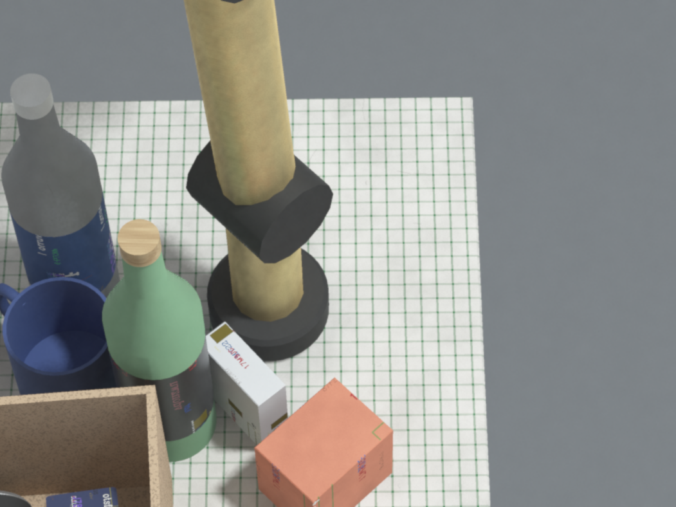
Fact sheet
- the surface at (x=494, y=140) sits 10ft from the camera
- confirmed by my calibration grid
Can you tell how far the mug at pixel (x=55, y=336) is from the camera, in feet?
roughly 6.2ft
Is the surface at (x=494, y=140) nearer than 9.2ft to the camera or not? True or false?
false
